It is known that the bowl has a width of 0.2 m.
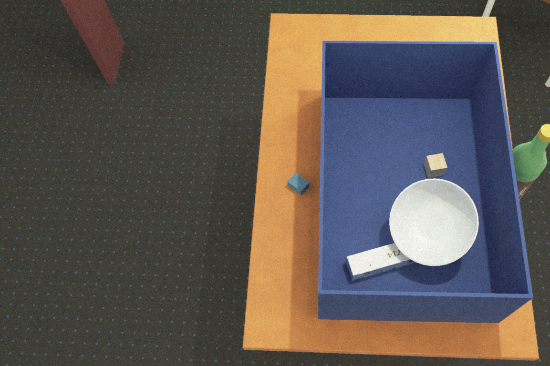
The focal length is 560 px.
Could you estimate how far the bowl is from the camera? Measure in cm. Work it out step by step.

True size = 20.0 cm, as given
Edge pixels: (389, 222), (478, 222)
Size in pixels = 478 - 389 = 89 px
Depth = focal length × true size / size in pixels = 560 × 20.0 / 89 = 125.8 cm
